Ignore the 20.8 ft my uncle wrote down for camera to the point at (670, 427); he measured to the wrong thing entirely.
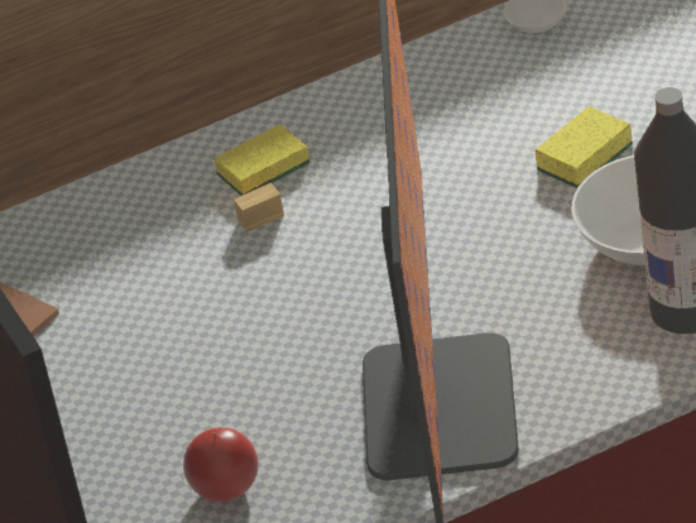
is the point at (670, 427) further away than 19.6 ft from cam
No
